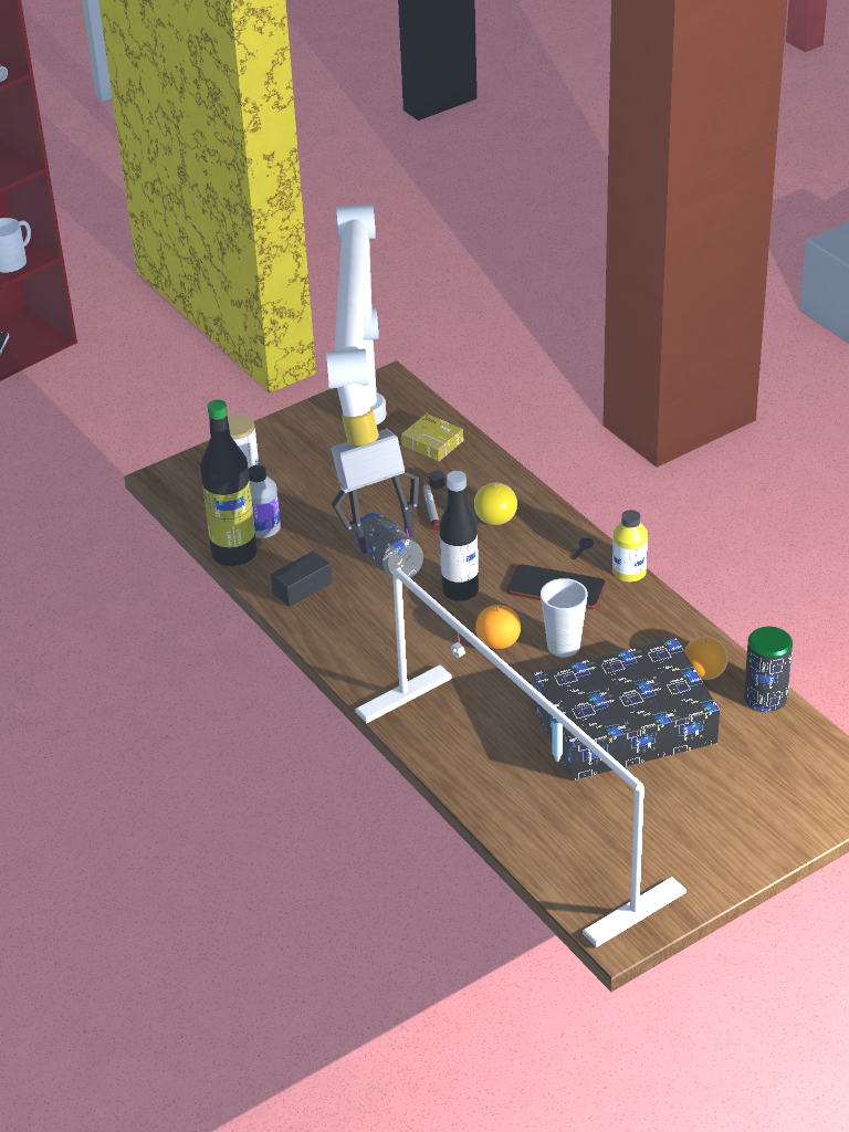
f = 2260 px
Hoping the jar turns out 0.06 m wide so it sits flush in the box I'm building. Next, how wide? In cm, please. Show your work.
Distance from the camera ≈ 347.7 cm
Edges: (373, 561), (402, 531)
Apparent size = √((402 - 373)² + (561 - 531)²) = 42 px
Actual size = distance from the camera · apparent size / focal length = 347.7 · 42 / 2260 = 6.5 cm
